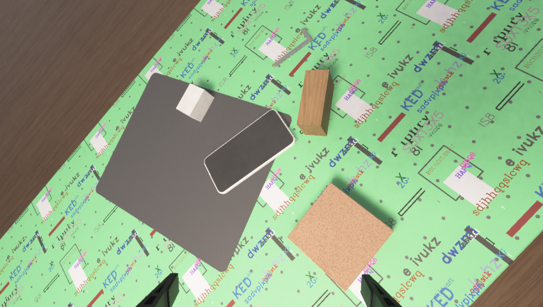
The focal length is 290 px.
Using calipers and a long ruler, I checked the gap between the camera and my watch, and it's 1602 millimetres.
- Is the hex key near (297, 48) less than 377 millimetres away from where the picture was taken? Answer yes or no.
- no
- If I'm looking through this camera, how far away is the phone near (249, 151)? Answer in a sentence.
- I'd estimate 467 millimetres.
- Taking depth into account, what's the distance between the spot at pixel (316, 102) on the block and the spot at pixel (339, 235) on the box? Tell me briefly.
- Close to 180 millimetres.
